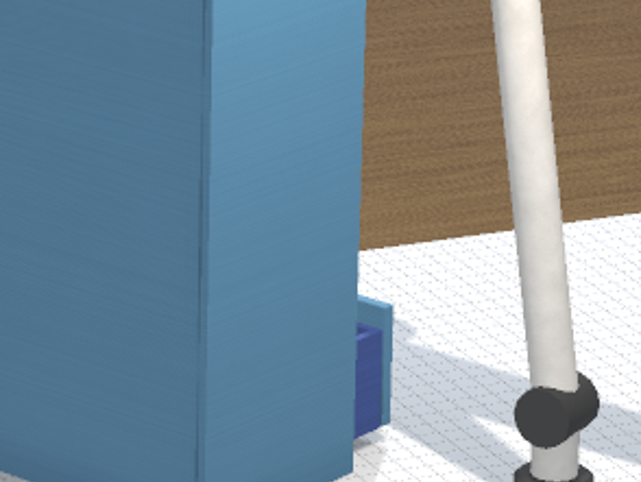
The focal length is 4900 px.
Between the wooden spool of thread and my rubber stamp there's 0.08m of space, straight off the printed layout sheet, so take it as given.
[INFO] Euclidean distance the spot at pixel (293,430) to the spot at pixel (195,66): 0.38m
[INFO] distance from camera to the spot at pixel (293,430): 4.24m
